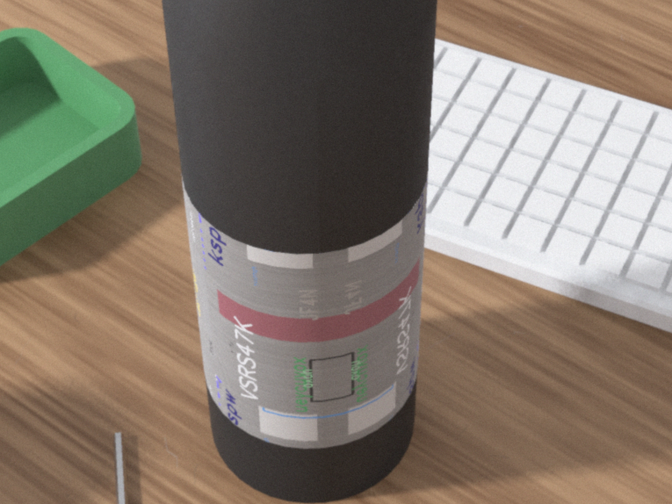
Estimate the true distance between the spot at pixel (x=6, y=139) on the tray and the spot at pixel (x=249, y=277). ~284 mm
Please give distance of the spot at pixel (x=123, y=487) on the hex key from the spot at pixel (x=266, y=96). ~232 mm
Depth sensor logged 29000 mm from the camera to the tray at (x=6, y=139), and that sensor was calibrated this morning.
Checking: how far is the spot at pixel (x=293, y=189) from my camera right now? ~495 mm
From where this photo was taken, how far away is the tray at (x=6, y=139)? It looks closer to 775 mm, so I'd double-check that 29000 mm.
